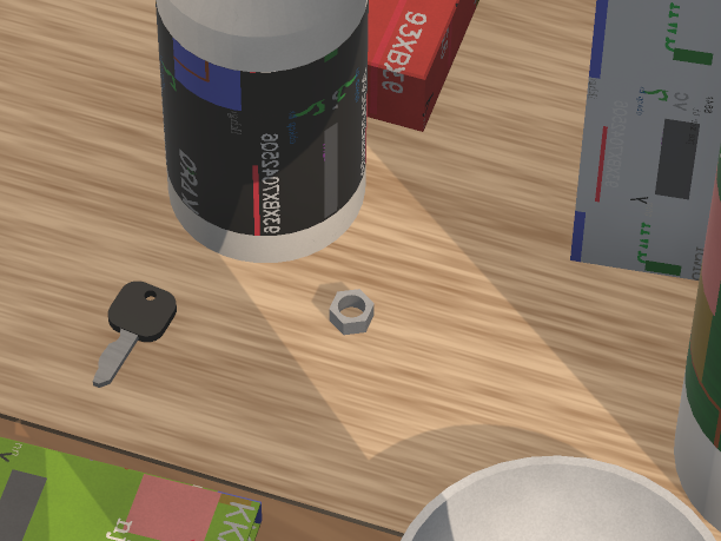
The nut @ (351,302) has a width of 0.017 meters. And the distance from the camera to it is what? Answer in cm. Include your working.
Physical size ≈ 1.7 cm (as stated)
Endpoints: (329, 311), (374, 311)
Apparent size = 374 − 329 = 45 px
Focal length ≈ 3280 px
Depth = focal length × physical size ÷ apparent size = 3280 × 1.7 ÷ 45 = 123.9 cm
